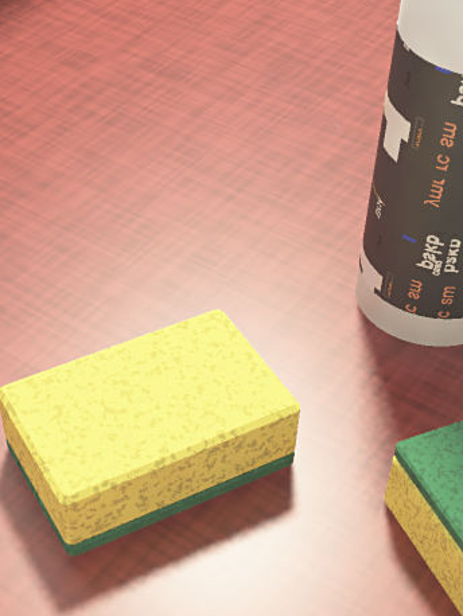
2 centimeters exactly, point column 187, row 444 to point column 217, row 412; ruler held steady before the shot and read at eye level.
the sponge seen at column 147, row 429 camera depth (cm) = 39.6
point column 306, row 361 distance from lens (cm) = 47.8
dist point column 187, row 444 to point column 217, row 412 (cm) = 2
